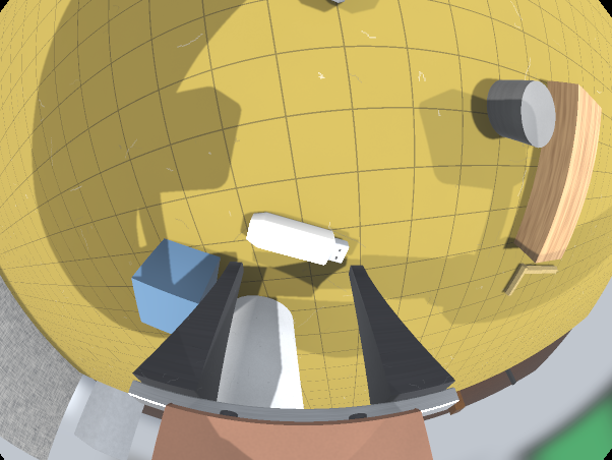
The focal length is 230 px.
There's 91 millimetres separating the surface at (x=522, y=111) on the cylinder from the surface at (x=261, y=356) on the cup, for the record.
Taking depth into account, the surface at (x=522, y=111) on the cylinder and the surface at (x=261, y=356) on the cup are 91 millimetres apart.
